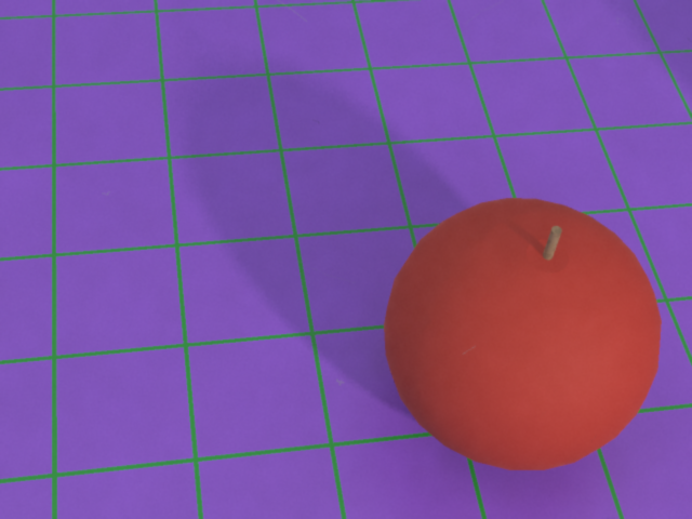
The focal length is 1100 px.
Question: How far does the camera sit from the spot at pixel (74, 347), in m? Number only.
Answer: 0.326

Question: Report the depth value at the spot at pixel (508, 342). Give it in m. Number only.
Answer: 0.264

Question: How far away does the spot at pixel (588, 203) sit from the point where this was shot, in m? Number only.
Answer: 0.377

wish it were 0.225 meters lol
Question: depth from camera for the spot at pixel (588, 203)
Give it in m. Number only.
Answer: 0.377

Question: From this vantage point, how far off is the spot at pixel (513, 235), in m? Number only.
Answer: 0.277

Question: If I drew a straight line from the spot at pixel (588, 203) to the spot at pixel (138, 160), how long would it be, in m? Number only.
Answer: 0.155

